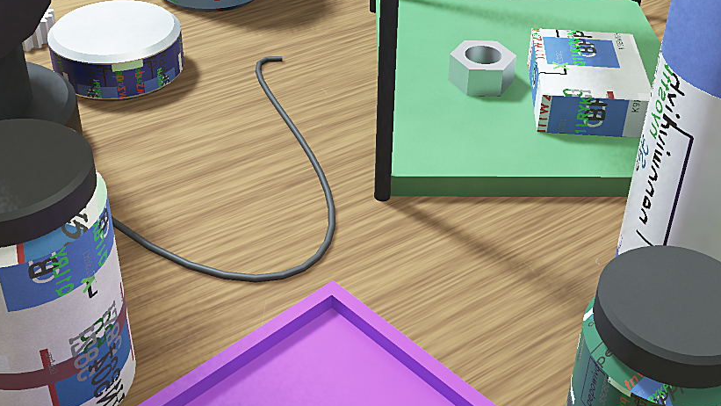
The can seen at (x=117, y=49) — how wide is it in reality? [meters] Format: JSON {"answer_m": 0.08}
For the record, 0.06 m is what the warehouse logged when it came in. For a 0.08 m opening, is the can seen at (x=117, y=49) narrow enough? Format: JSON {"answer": true}
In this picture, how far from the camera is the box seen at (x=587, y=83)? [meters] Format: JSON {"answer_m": 0.42}
